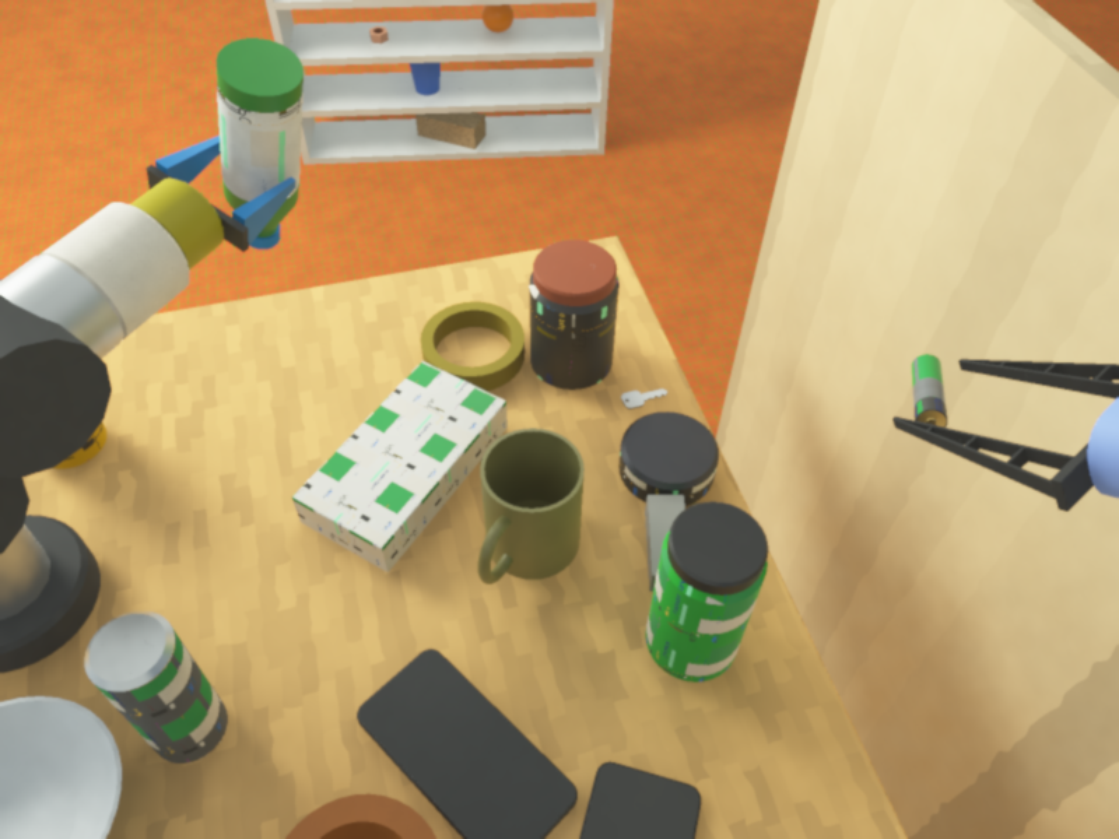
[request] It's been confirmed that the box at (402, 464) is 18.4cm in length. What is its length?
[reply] 18.4cm
